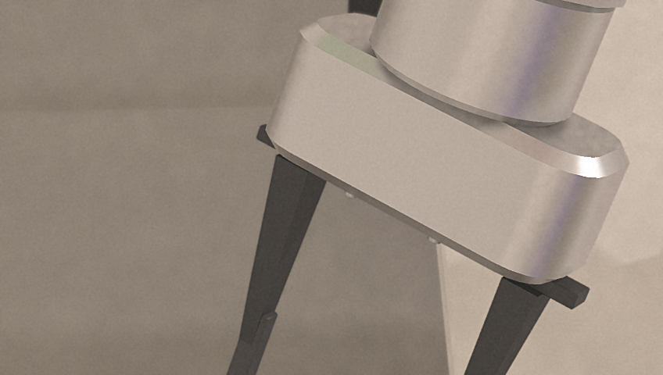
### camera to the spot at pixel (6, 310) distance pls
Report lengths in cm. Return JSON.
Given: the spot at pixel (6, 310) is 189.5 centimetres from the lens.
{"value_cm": 189.5}

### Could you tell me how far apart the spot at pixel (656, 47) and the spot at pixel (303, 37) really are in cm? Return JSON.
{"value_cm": 59.8}

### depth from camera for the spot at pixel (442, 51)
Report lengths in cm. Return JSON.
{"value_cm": 55.2}

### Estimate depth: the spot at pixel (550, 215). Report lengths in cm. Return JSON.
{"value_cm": 55.6}

